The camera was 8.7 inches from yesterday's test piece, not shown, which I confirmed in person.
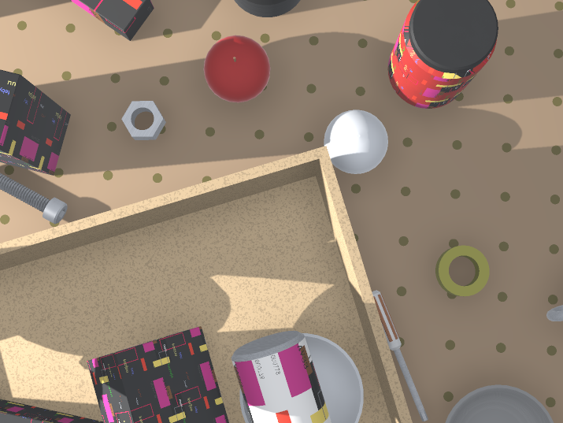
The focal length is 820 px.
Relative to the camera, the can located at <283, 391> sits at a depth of 30 inches.
